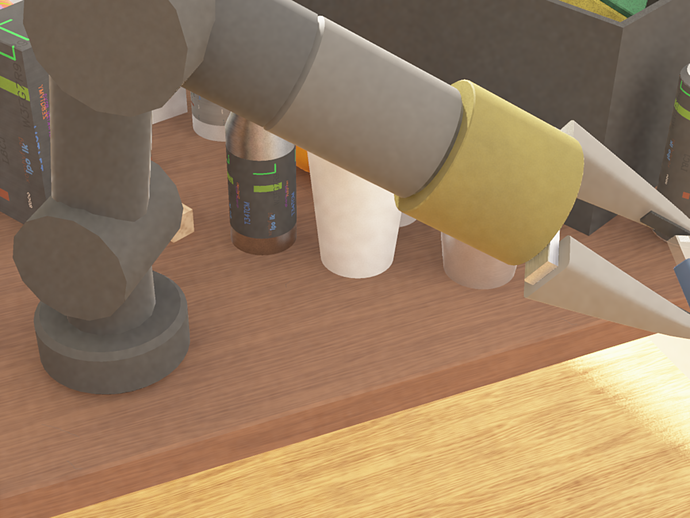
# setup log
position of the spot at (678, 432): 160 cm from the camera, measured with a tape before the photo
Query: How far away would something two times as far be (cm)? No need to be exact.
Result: 320
